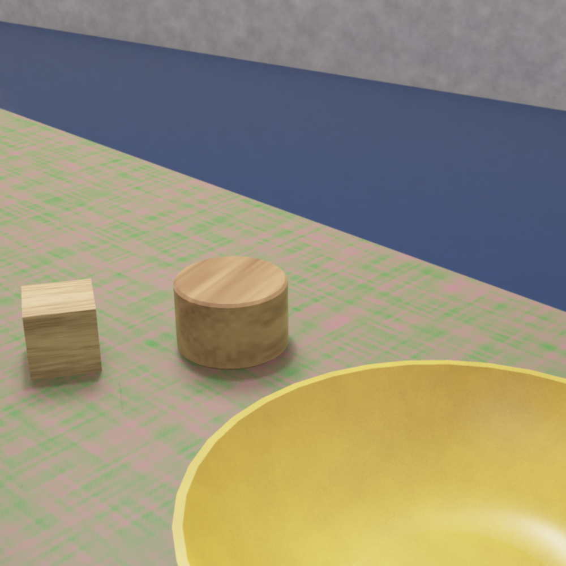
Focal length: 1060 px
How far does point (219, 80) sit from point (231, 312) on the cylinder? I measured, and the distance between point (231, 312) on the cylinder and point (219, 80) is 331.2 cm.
331.2 cm
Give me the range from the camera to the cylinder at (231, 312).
about 41 cm
